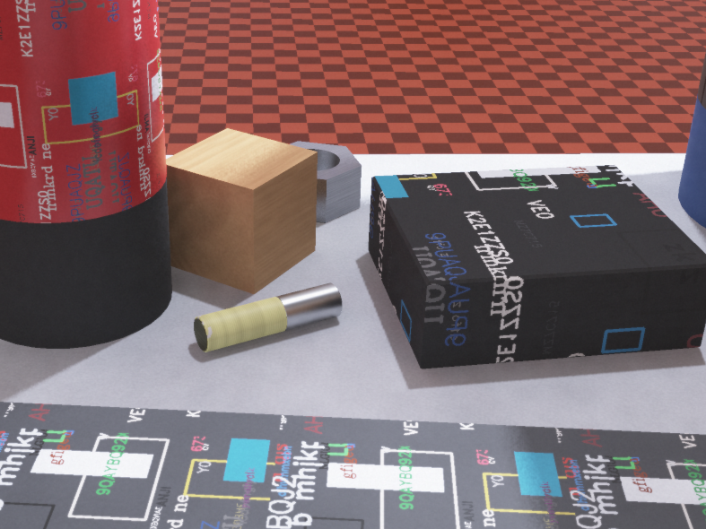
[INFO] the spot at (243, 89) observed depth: 230.6 centimetres.
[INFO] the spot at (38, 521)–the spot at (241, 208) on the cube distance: 13.7 centimetres.
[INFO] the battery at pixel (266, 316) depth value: 31 centimetres.
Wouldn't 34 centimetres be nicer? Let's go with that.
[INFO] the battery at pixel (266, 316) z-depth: 31 centimetres.
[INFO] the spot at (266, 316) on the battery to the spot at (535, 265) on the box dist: 7.7 centimetres.
